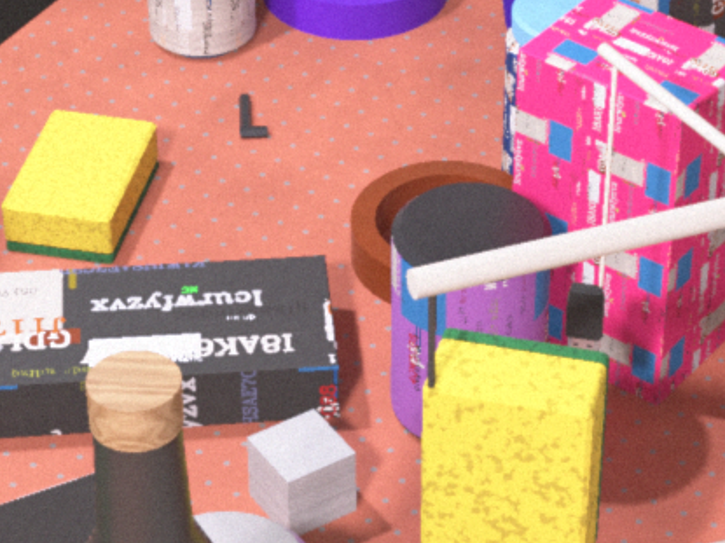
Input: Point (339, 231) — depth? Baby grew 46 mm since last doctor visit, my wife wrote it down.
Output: It's about 1398 mm away.
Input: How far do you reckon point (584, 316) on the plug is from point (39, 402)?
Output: Roughly 272 mm in a straight line.
